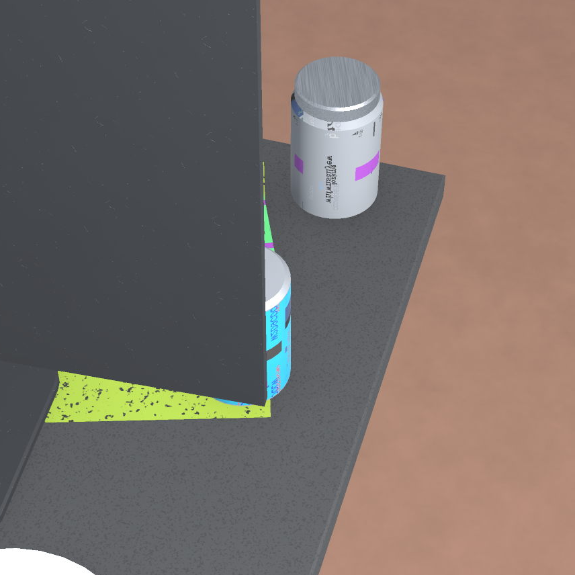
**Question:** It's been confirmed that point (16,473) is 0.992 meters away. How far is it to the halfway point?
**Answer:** 0.496 meters

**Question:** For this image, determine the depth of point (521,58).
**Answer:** 2.427 meters

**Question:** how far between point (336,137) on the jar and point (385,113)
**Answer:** 1.233 meters

